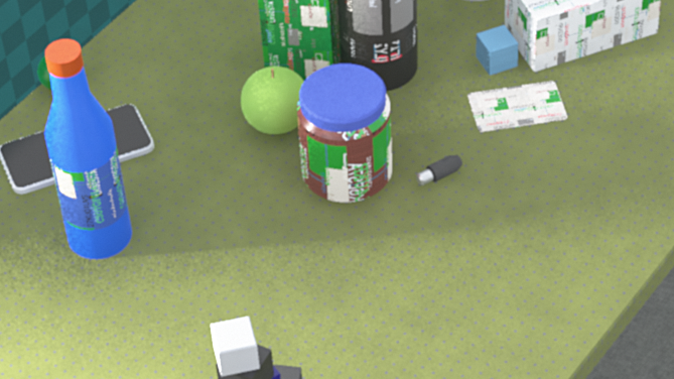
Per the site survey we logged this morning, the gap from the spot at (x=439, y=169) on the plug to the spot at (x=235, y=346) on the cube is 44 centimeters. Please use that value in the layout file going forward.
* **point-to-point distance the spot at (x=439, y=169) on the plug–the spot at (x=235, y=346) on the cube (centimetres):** 44
